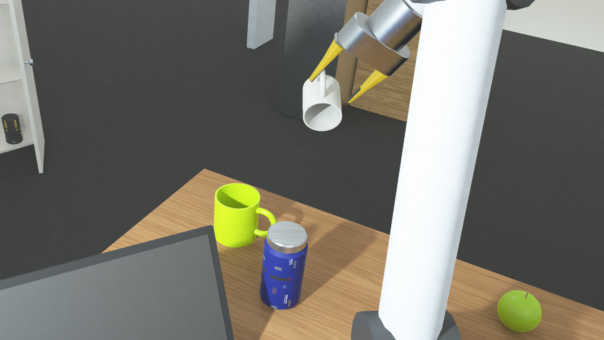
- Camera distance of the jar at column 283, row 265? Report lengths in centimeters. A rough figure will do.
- 74 centimetres
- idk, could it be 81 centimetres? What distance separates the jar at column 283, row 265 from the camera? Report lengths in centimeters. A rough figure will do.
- 74 centimetres
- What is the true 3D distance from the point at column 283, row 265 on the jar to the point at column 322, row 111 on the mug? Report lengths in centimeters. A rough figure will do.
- 37 centimetres
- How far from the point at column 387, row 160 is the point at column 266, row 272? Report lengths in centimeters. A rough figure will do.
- 192 centimetres
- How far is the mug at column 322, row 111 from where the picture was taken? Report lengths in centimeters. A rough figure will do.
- 101 centimetres
